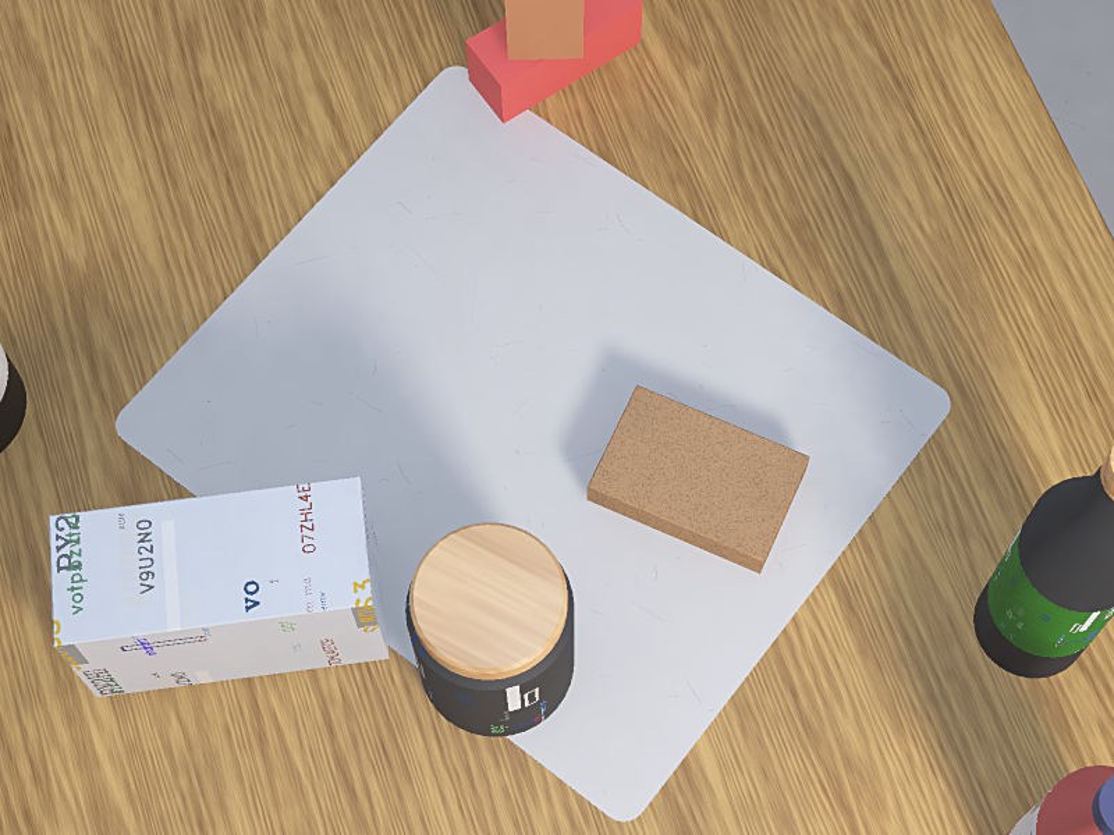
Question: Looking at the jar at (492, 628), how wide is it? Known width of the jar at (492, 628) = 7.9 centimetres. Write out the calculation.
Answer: Real size ≈ 7.9 cm, as given
So the width is 7.9 cm.
